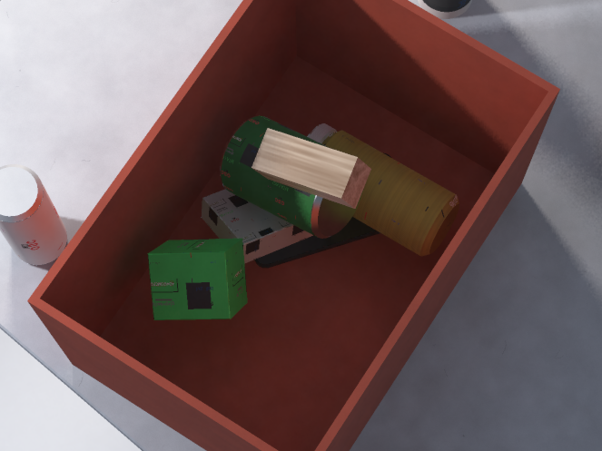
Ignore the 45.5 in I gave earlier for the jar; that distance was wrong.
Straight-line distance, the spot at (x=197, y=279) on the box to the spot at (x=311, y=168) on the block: 5.6 in.
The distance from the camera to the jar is 50.3 in.
